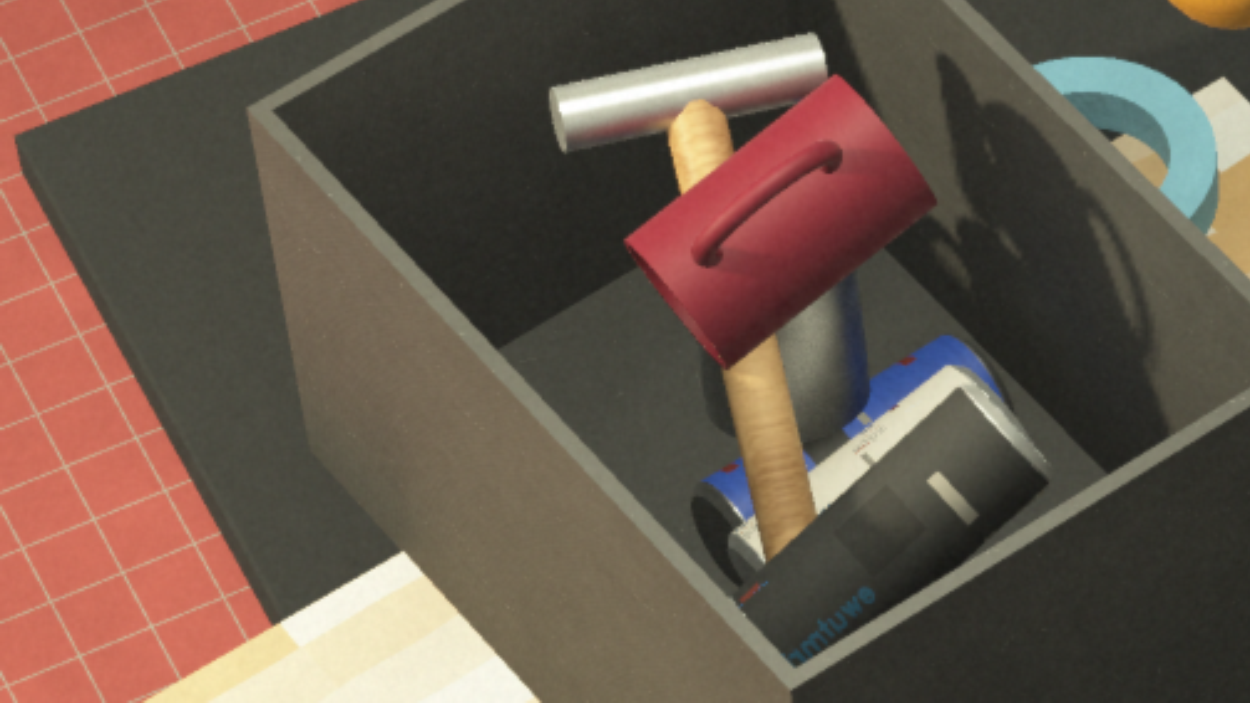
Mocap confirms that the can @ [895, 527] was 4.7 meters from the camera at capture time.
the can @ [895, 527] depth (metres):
4.7
